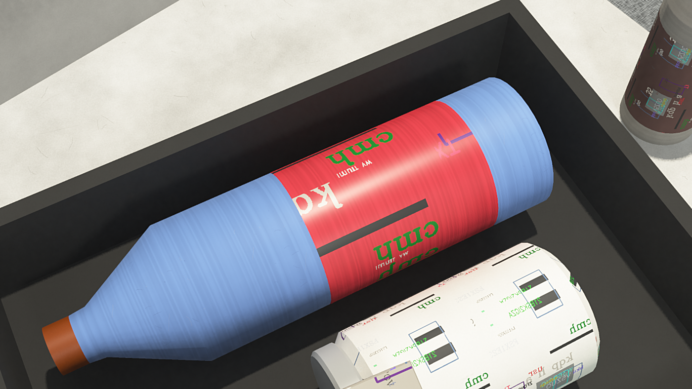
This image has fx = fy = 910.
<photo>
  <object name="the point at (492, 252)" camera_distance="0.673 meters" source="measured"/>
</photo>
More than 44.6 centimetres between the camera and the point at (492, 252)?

yes

